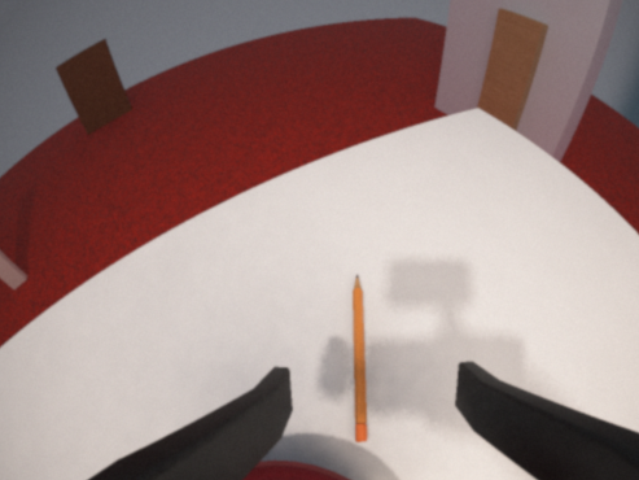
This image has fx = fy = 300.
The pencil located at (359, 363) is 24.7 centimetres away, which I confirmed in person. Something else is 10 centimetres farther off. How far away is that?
That would be 34.7 centimetres.
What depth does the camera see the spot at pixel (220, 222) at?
38.5 centimetres from the camera.
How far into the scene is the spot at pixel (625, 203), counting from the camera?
It's 156.7 centimetres away.
